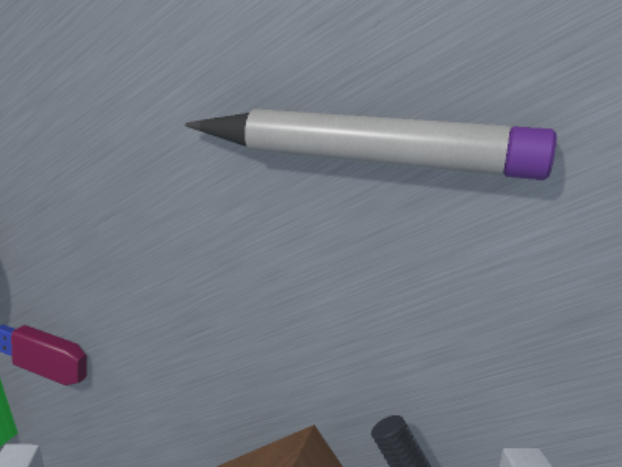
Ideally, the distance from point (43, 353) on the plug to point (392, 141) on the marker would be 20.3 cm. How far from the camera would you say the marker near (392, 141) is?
approx. 15.6 cm
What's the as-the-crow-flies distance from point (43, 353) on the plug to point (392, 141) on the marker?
approx. 17.5 cm
